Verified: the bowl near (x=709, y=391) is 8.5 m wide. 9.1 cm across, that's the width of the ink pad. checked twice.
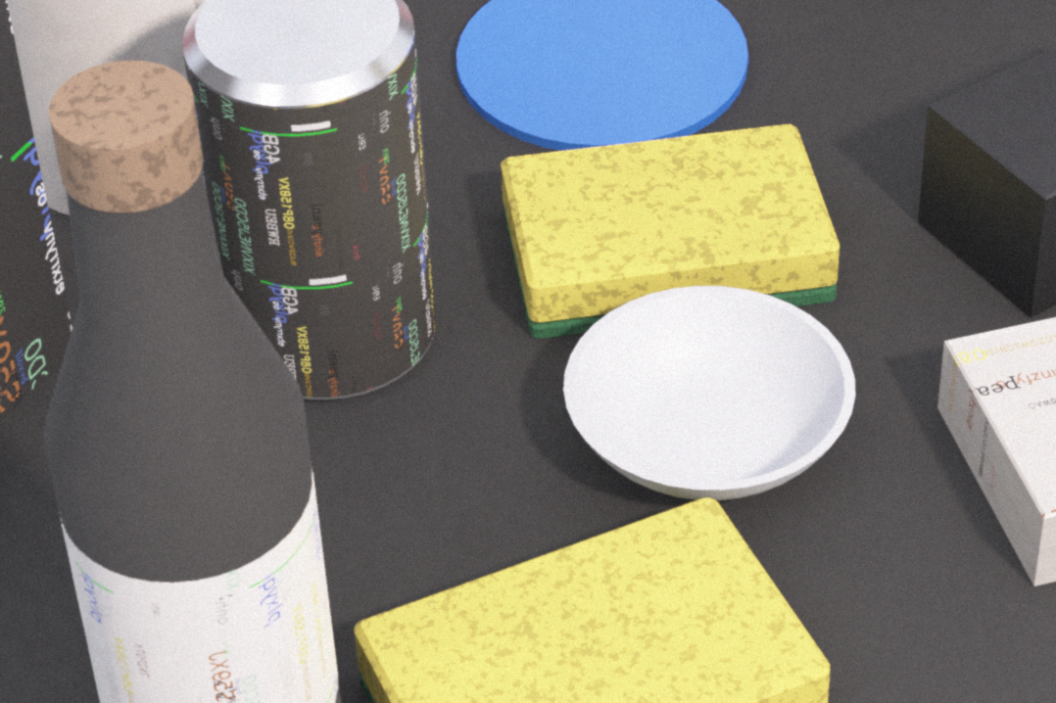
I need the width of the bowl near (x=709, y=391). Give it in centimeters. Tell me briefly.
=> 8.5 m can't be right. It looks like about 8.5 cm.
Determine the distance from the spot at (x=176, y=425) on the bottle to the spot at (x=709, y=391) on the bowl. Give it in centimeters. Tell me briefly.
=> About 25.8 cm apart.
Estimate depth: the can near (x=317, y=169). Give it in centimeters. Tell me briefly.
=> 75.5 cm from the camera.
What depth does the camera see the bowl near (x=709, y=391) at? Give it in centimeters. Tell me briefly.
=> Its depth is about 81.5 cm.
